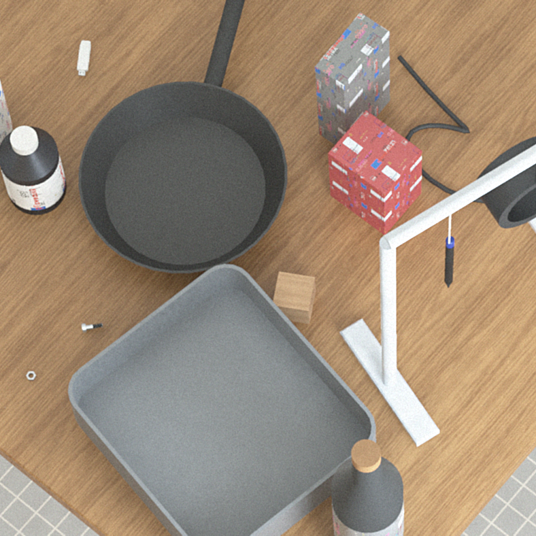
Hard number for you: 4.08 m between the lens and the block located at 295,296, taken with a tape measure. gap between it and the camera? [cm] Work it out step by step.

Distance = 408.0 cm (given)
Answer: 408.0 cm
